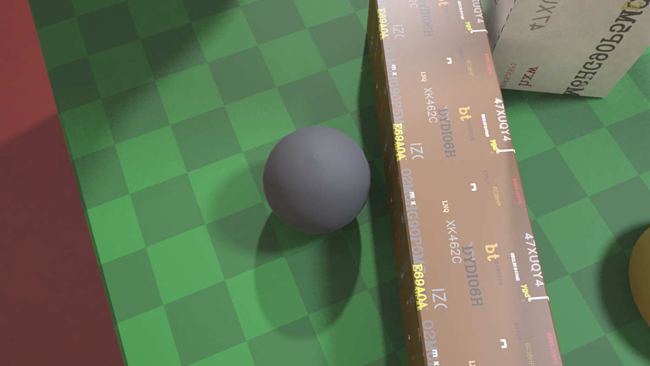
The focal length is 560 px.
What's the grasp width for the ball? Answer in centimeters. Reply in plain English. The width of the ball is 4.1 centimetres.
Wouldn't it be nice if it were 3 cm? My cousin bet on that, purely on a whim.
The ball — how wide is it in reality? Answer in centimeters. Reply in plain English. For the ball, the width is 4.1 centimetres.
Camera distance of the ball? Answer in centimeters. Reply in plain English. The distance between the lens and the ball is 20.1 centimetres.
